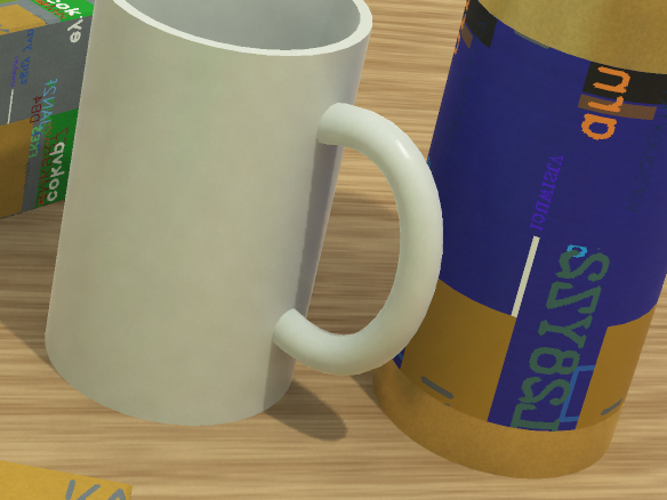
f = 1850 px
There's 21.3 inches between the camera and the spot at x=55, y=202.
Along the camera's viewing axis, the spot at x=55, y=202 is 21.3 inches out.
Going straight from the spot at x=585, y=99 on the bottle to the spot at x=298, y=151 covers 2.6 inches.
